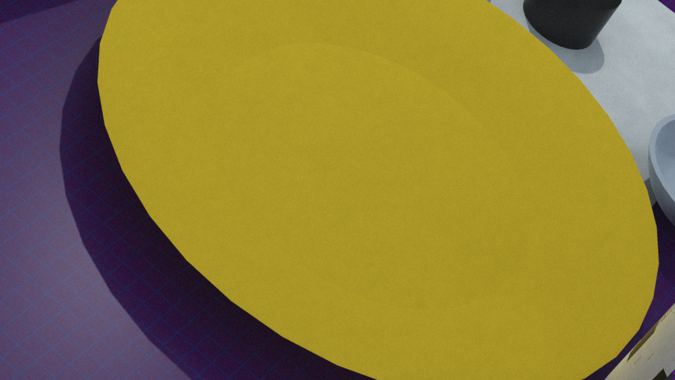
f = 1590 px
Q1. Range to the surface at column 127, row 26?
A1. Depth: 65.1 cm.

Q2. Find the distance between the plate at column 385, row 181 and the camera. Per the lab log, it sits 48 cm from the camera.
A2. 48 cm.

